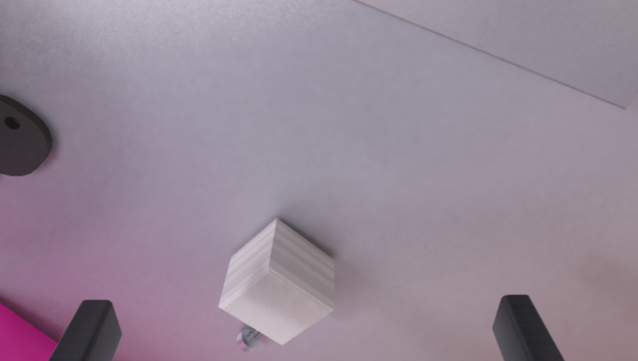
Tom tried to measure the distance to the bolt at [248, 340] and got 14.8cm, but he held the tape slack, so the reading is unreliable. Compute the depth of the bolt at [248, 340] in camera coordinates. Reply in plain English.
About 18.5cm.
